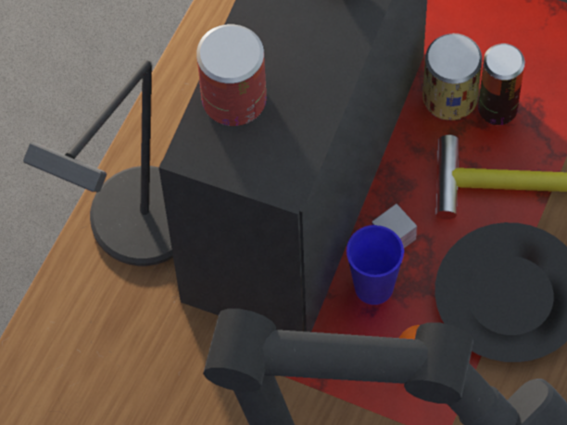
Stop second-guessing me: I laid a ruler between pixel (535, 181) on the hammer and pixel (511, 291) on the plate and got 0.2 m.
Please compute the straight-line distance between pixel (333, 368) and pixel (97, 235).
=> 0.89 m.
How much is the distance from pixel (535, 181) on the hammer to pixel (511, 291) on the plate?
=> 0.2 m.
